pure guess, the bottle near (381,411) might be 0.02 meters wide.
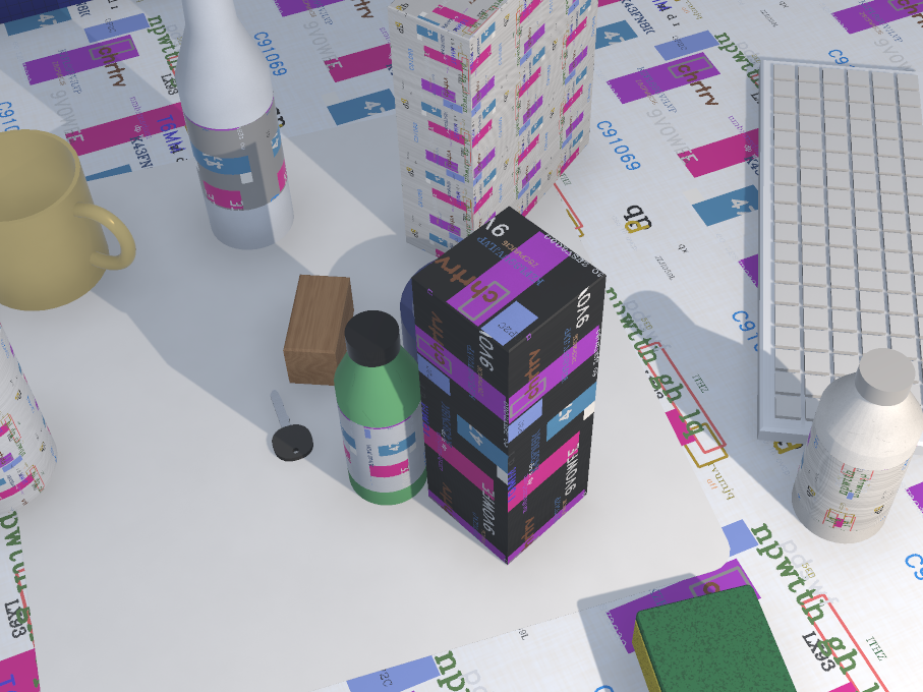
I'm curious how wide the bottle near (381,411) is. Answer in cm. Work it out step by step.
Distance ≈ 78.9 cm
Edge pixels: (338, 411), (420, 404)
Size in pixels = √((420 − 338)² + (411 − 404)²) = 82 px
Focal length ≈ 1380 px
Real size = distance × size in pixels ÷ focal length = 78.9 × 82 ÷ 1380 = 4.7 cm
